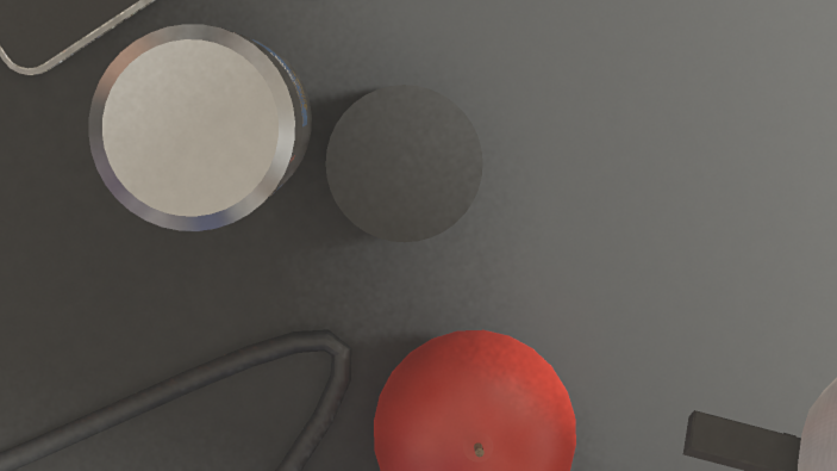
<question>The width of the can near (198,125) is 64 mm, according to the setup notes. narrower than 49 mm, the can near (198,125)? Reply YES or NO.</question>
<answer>NO</answer>
